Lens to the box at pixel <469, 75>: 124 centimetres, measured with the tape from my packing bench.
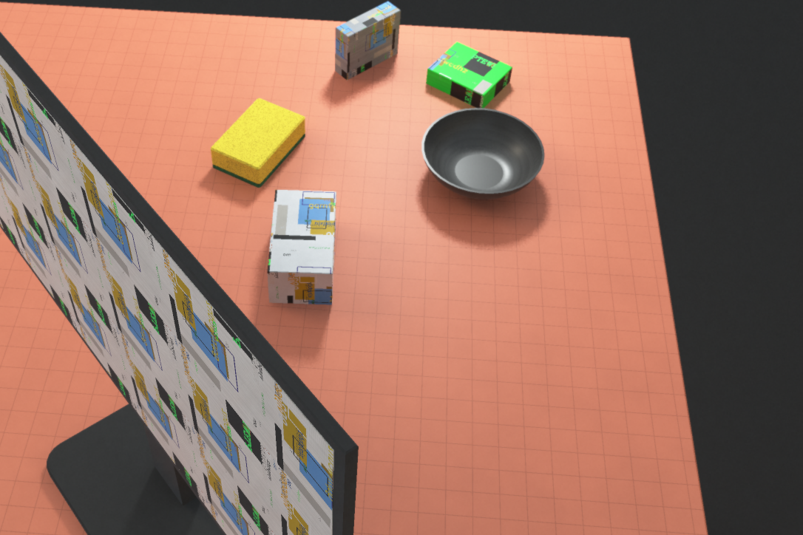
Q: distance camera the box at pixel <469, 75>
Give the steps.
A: Depth ~ 124.0 cm (as stated)
Answer: 124.0 cm
